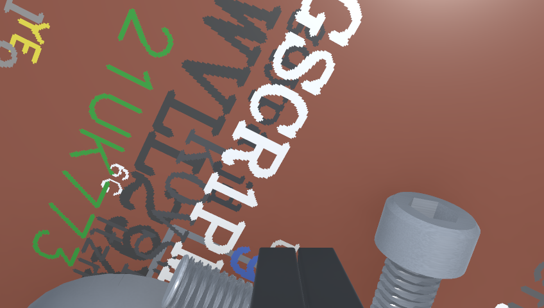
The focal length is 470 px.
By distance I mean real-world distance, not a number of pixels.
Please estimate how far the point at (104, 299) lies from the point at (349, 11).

~0.102 metres

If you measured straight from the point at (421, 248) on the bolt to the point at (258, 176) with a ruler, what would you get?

~0.048 metres

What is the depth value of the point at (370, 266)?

~0.144 metres

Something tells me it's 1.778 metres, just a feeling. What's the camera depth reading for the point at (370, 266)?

~0.144 metres

